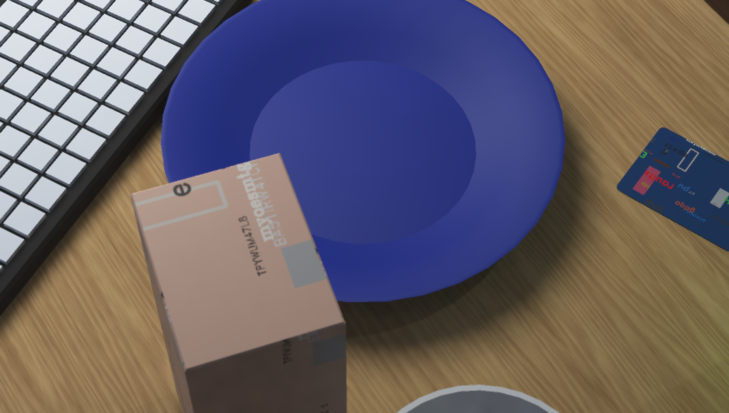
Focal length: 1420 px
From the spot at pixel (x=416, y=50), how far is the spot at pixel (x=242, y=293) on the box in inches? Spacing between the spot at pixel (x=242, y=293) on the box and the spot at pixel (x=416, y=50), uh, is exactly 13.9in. 13.9in
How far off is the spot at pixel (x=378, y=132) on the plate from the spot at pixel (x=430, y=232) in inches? 3.2in
